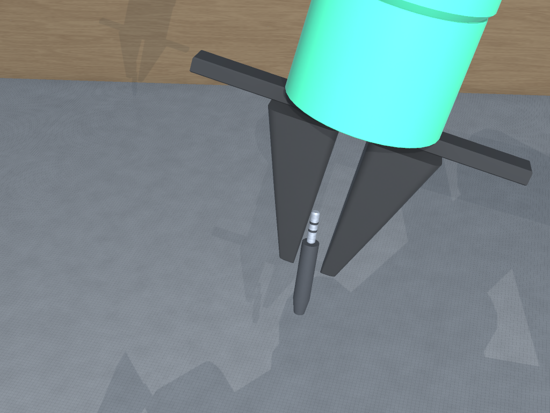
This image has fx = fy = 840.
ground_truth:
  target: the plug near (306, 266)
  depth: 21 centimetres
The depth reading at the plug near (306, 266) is 21 centimetres.
